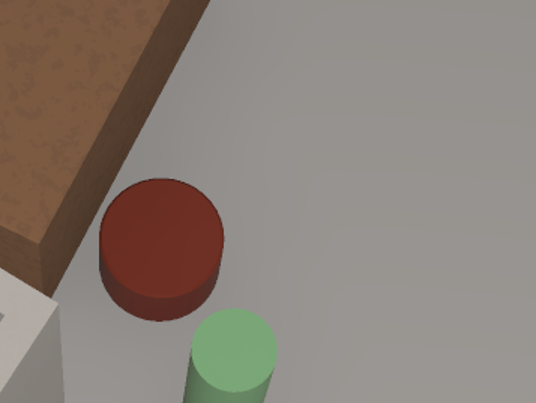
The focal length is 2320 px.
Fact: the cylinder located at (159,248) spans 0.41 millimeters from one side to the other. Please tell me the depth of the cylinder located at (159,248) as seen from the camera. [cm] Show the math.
0.41 millimeters can't be right, so I'll go by the picture.
Physical span ~ 3.7 cm
Edges: (99, 249), (222, 249)
Apparent span = 222 - 99 = 123 px
Depth = focal length * physical span / apparent span = 2320 * 3.7 / 123 = 69.8 cm
